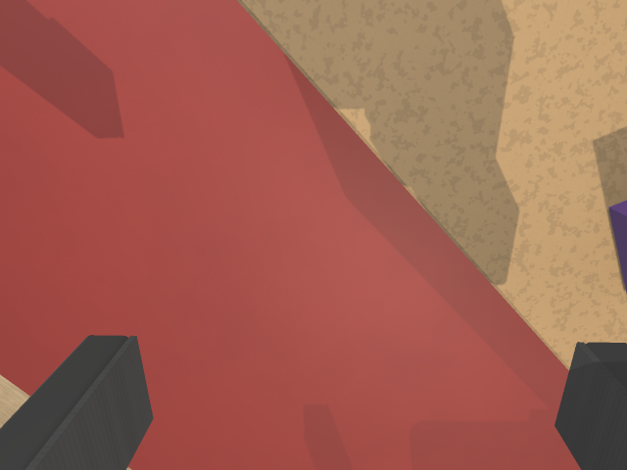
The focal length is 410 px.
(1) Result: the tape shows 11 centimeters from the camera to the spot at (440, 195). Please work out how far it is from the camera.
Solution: 11 centimeters
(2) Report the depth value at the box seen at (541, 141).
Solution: ~10.4 centimeters
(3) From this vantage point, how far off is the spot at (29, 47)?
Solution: ~17.1 centimeters
